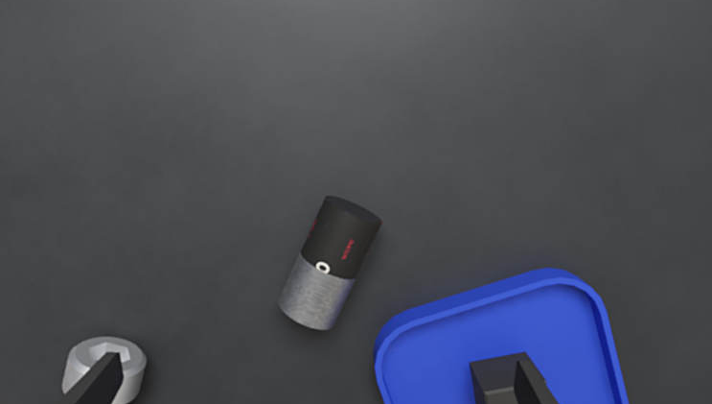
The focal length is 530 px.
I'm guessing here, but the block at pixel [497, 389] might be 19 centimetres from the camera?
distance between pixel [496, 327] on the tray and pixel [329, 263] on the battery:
9 centimetres
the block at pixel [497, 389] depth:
22 centimetres
